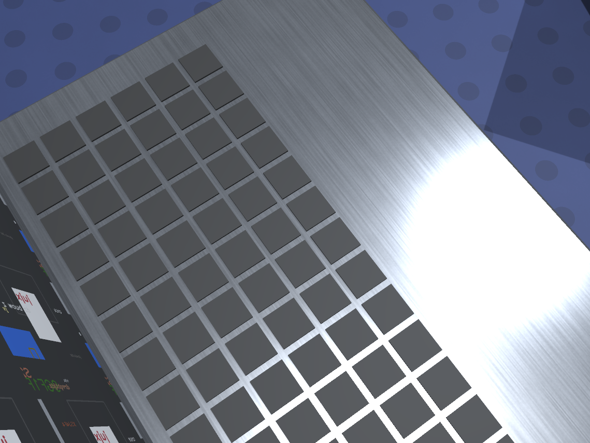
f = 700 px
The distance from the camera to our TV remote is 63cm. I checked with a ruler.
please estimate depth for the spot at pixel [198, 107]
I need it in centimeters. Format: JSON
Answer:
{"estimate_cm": 33.9}
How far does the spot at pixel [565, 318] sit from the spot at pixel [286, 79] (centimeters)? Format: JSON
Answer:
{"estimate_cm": 16.9}
